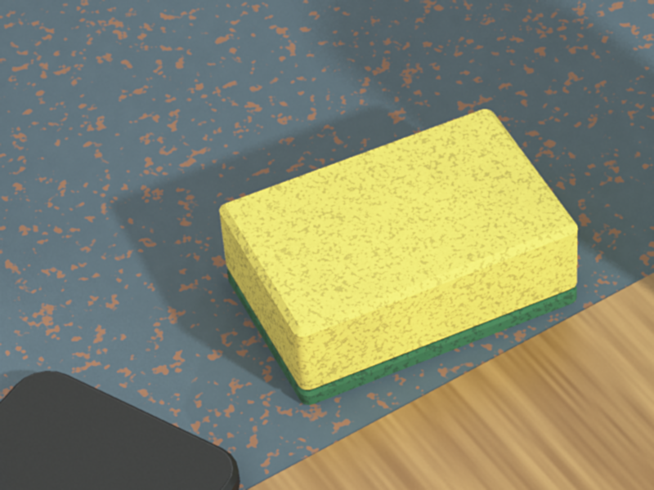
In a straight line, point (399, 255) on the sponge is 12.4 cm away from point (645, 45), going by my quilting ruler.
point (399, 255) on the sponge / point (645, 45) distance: 12.4 cm
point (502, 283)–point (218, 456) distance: 8.1 cm
